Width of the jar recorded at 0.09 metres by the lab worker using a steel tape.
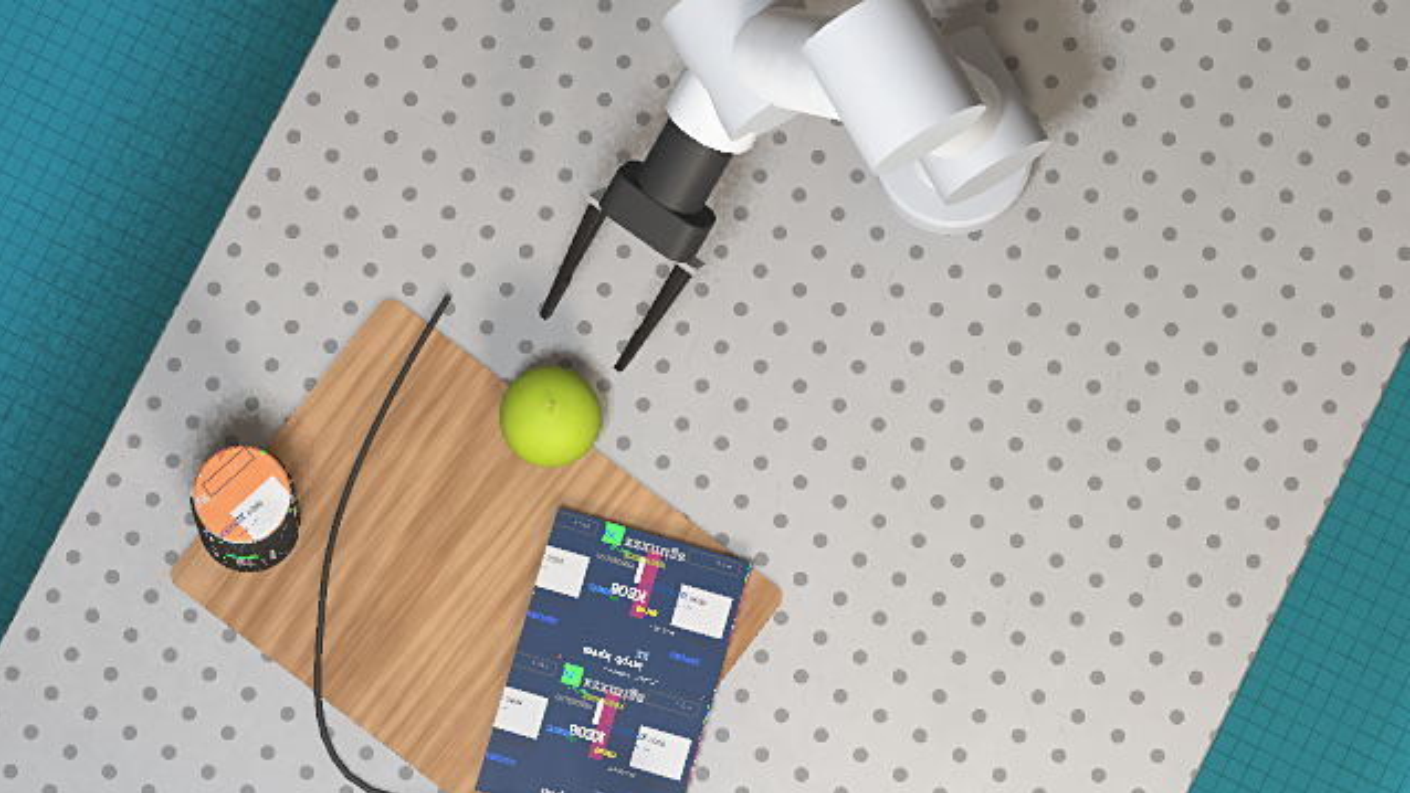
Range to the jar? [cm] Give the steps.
True size ≈ 9.0 cm (your figure)
Endpoints: (195, 523), (295, 494)
Size in the image = √((295 − 195)² + (523 − 494)²) = 104 px
Focal length ≈ 6070 px
Depth = focal length × true size / size in the image = 6070 × 9.0 / 104 = 525.3 cm
